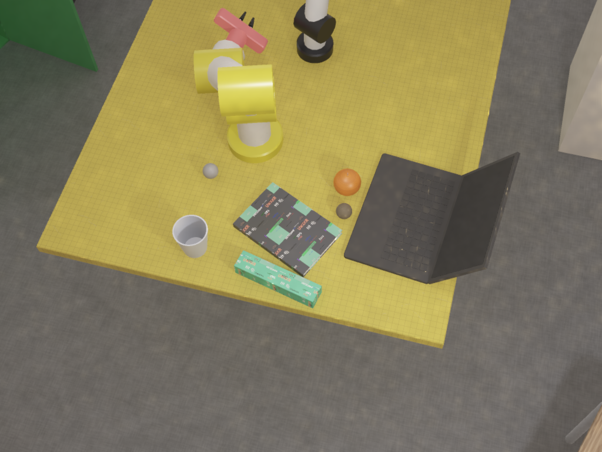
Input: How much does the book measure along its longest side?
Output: 0.22 m
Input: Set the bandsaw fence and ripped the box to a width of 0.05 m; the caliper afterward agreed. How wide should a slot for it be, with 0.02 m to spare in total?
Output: 0.07 m
